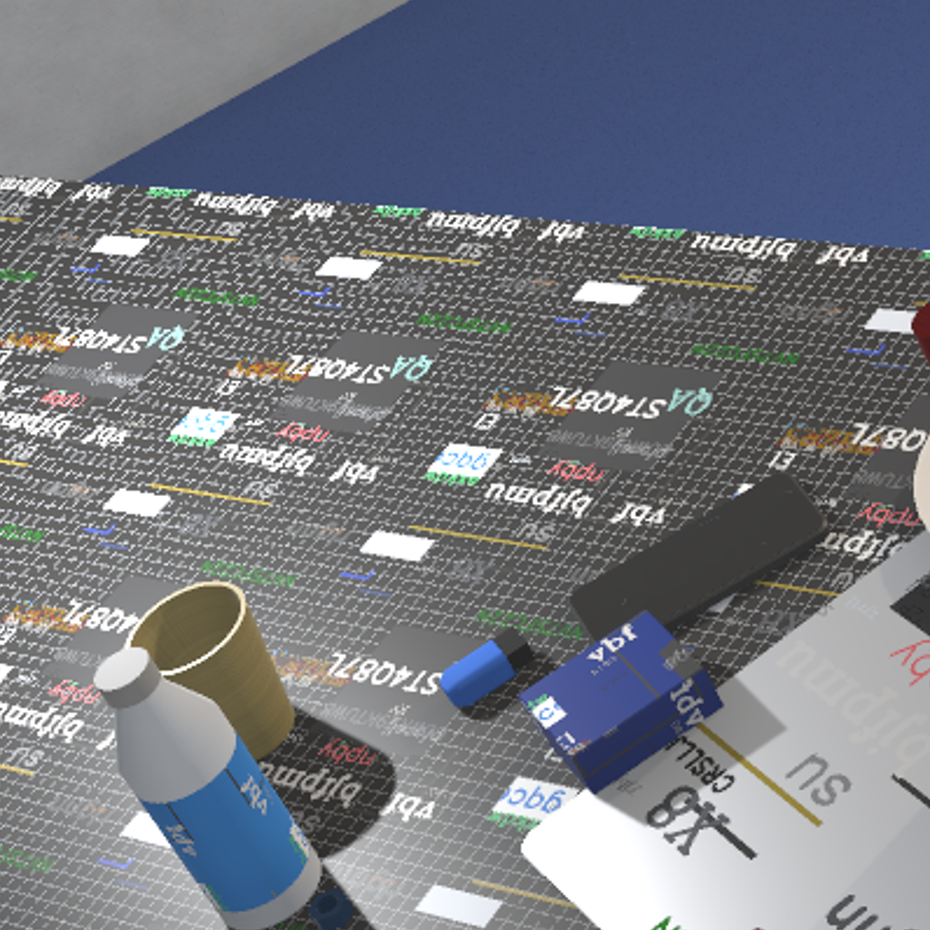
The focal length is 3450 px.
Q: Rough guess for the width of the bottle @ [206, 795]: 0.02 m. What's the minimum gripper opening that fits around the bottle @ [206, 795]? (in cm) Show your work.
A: Depth ≈ 172.9 cm
Edges: (153, 817), (248, 754)
Span in the image = √((248 - 153)² + (817 - 754)²) = 114 px
Physical span = depth × span in the image / focal length = 172.9 × 114 / 3450 = 5.7 cm
